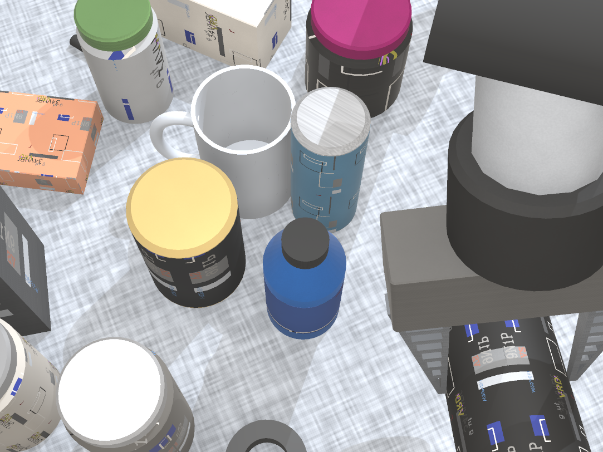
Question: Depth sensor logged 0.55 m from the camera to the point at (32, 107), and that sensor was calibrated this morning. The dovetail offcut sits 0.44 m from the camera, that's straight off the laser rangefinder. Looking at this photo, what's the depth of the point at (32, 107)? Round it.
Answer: The depth is 0.55 m.

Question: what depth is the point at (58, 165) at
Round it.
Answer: It's 0.53 m away.

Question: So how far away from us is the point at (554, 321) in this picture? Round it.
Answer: 0.52 m.

